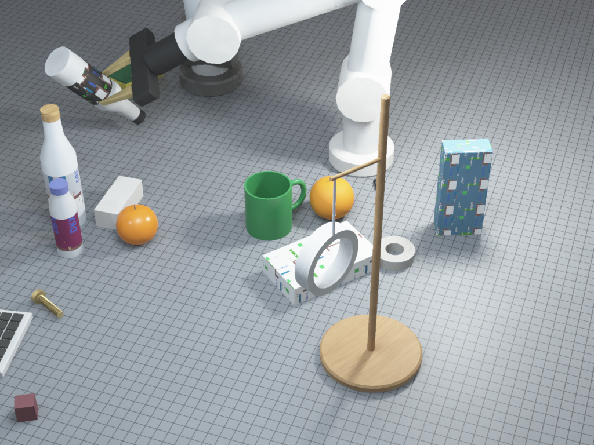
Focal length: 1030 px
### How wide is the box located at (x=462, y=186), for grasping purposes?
Around 9 cm

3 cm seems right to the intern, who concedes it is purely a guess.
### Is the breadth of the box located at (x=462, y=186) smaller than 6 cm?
No

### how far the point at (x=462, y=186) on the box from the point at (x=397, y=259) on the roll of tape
Around 17 cm

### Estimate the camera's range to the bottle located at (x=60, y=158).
Around 172 cm

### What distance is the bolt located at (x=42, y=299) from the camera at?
Around 164 cm

